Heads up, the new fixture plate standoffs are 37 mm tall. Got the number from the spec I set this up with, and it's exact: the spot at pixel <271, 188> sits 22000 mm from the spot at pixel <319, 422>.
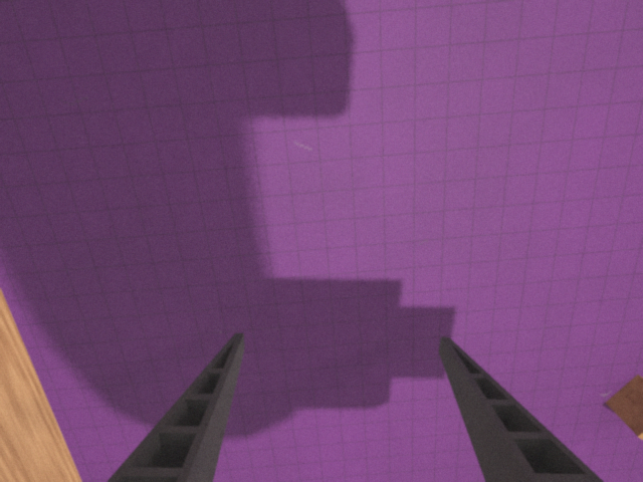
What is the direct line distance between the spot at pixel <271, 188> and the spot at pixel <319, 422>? That 22000 mm doesn't fit this picture. I'd estimate 99 mm.
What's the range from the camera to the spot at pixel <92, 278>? 134 mm.
